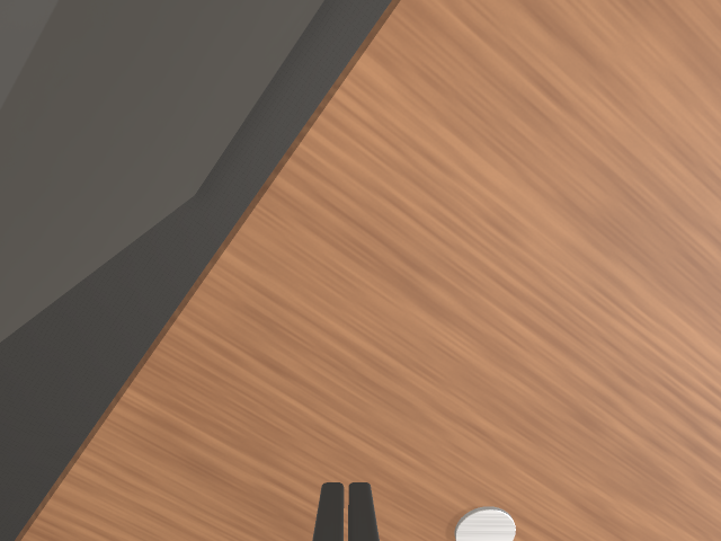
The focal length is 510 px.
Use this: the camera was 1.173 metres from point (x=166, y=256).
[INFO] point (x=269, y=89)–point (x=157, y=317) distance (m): 0.588
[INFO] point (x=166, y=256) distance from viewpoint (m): 1.173
